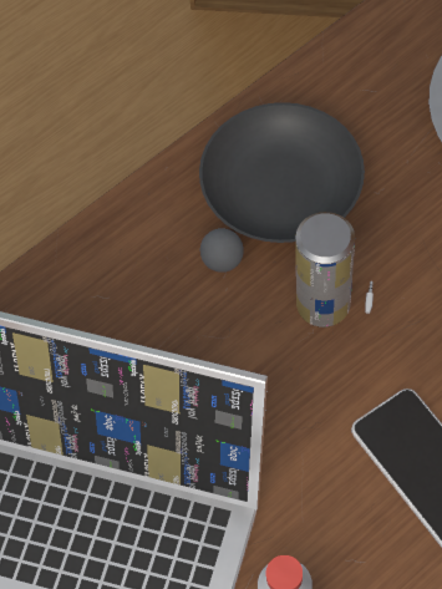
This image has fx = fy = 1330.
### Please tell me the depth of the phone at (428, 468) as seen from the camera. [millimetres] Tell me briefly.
Approximately 1205 mm.

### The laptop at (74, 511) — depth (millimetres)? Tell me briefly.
It's about 1202 mm away.

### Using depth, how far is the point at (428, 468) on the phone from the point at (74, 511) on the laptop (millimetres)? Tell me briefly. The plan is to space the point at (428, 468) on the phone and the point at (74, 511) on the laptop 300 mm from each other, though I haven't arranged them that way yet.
327 mm

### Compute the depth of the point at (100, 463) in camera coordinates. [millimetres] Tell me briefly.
Approximately 1211 mm.

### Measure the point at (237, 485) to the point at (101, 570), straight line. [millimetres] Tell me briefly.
Somewhere around 143 mm.

